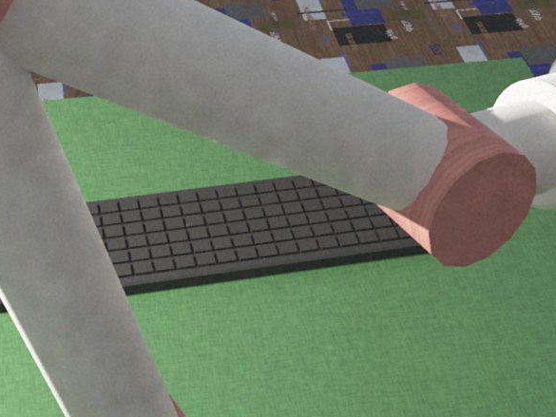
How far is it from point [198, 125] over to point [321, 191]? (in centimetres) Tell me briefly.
It comes to 66.7 cm.
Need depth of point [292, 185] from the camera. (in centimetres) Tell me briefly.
Roughly 118.2 cm.
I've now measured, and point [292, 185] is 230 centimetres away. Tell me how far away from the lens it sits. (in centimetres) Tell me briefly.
230 cm, going by the figure you gave.
